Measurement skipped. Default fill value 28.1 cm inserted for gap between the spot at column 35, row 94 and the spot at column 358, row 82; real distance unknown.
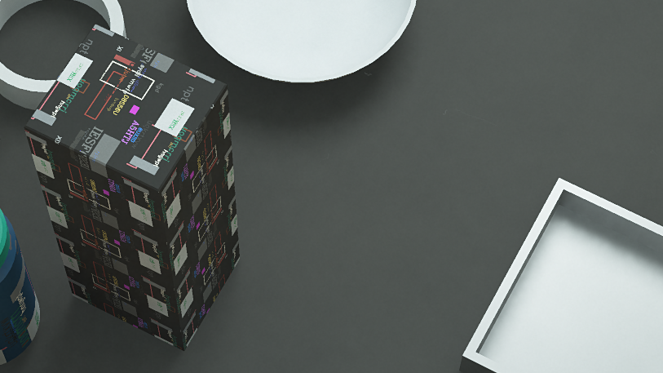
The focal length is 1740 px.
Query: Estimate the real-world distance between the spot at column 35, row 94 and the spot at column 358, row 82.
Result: About 20.1 cm apart.
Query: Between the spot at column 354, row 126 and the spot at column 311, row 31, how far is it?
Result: My estimate is 7.2 cm.
